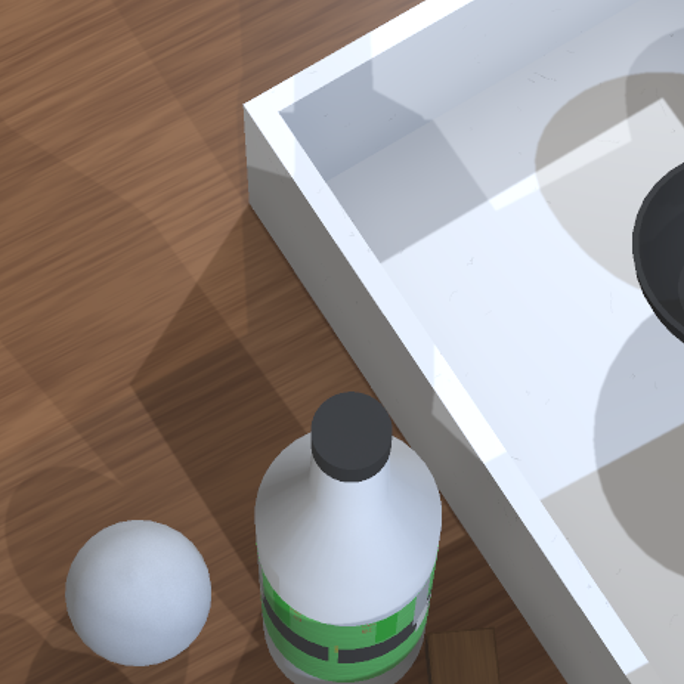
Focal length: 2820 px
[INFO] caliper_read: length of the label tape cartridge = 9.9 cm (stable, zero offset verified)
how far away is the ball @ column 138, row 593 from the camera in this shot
125.4 cm
